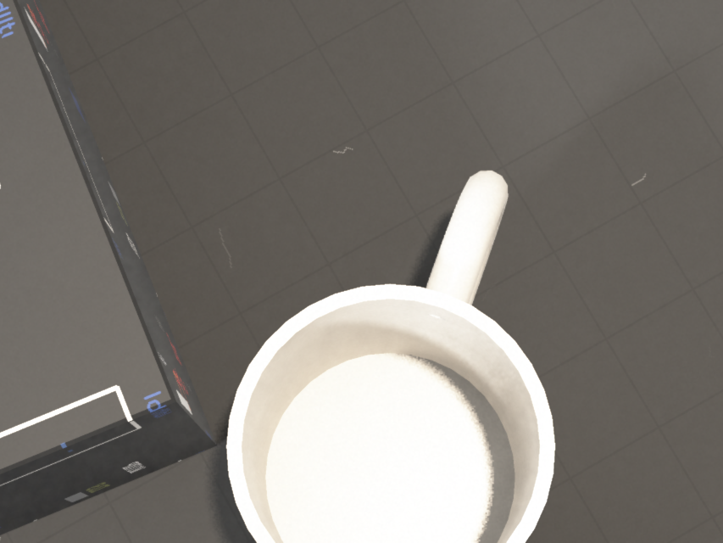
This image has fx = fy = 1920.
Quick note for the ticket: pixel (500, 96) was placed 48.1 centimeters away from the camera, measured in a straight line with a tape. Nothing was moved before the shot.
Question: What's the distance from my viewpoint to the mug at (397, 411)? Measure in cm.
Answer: 46.3 centimeters

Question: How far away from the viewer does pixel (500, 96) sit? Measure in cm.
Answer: 48.1 centimeters

